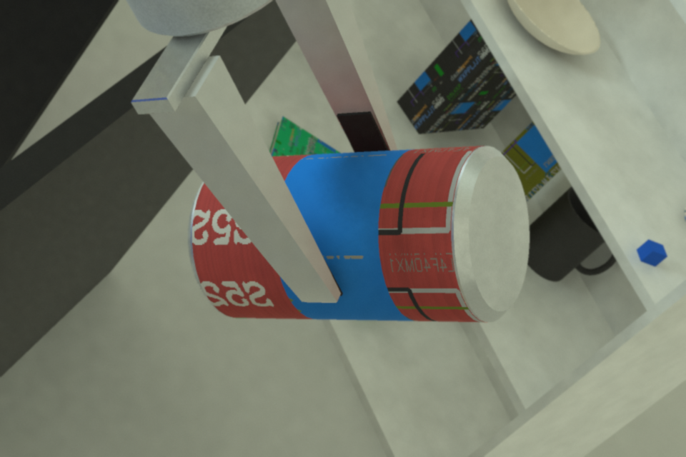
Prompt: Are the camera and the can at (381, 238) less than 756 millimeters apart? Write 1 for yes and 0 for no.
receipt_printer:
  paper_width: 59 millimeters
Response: 1

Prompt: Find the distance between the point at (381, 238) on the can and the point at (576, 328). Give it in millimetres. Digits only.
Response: 1501

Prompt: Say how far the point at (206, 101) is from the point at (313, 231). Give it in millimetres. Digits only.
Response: 95

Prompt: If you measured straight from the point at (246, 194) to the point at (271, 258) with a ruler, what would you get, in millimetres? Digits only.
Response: 39

